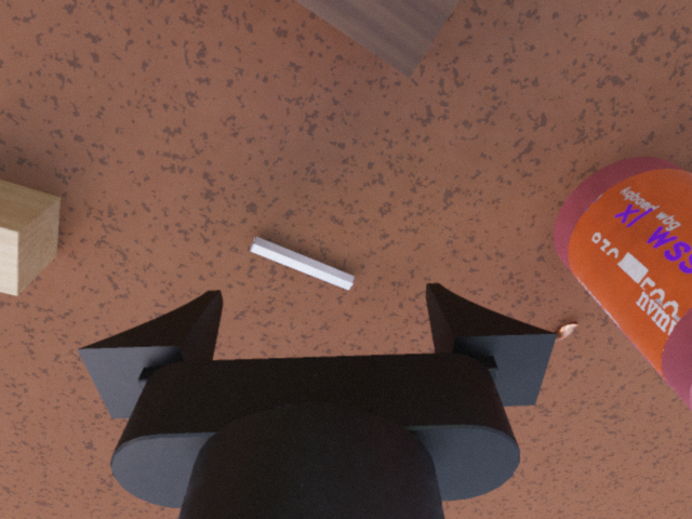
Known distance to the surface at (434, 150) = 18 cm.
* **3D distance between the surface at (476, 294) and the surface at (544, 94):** 9.6 cm
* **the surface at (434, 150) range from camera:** 18 cm
